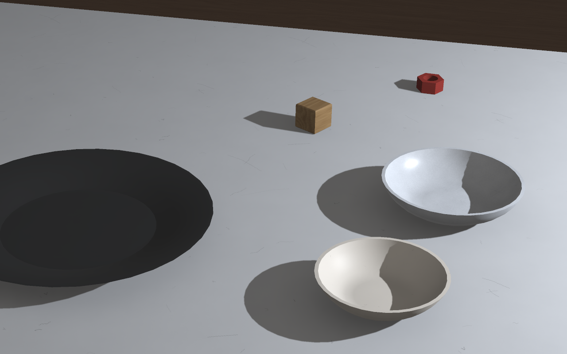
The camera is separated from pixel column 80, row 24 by 1.361 meters.
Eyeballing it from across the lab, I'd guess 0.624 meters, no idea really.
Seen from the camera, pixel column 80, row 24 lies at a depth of 1.361 meters.
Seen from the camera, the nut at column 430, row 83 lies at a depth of 1.192 meters.
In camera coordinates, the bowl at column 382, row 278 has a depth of 0.871 meters.
